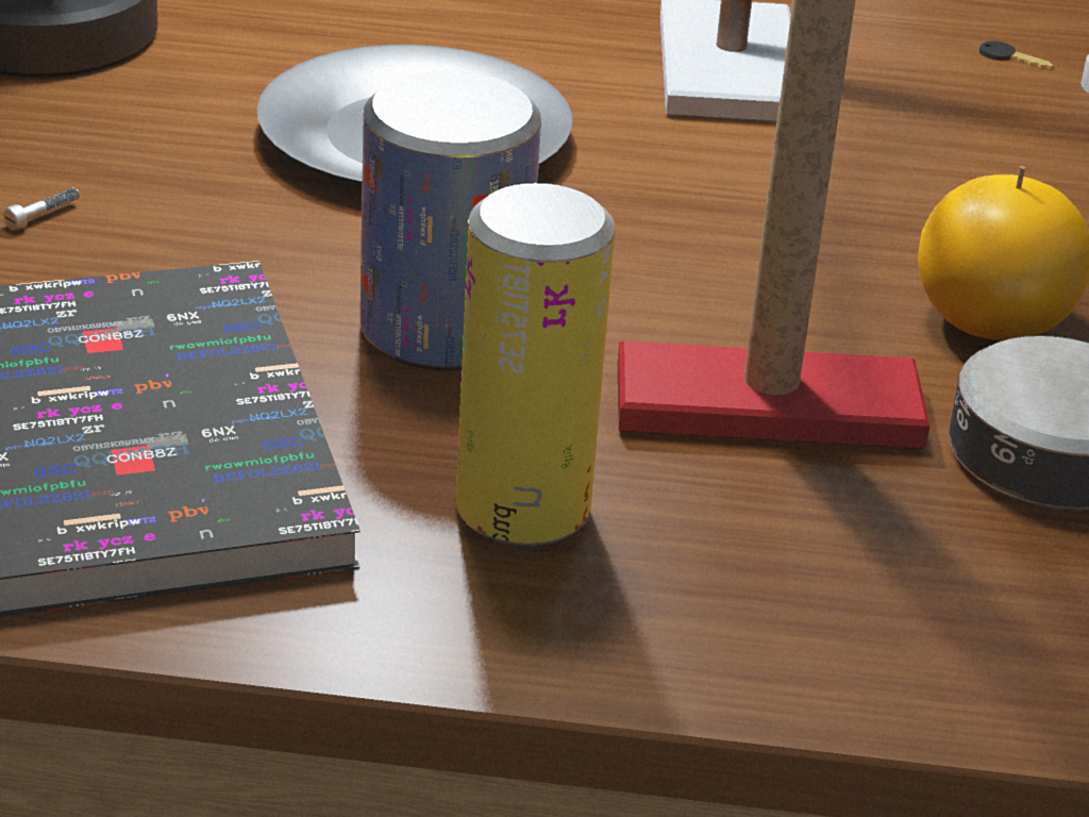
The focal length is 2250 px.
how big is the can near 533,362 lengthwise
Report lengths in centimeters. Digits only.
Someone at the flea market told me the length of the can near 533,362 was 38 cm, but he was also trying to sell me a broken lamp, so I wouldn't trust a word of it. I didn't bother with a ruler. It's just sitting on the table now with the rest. 13.9
